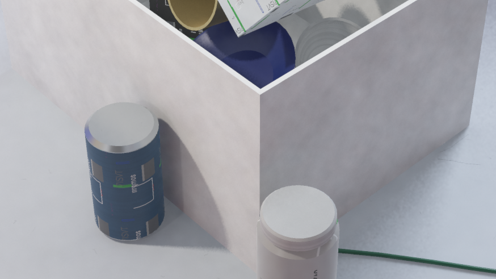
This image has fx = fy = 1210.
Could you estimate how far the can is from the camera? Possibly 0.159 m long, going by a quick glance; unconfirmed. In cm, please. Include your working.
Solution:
Real span ≈ 13.3 cm
Opposite edges: (118, 102), (134, 240)
Span in the image = √((134 − 118)² + (240 − 102)²) = 139 px
Distance from the camera = focal length × real span / span in the image = 1210 × 13.3 / 139 = 115.8 cm
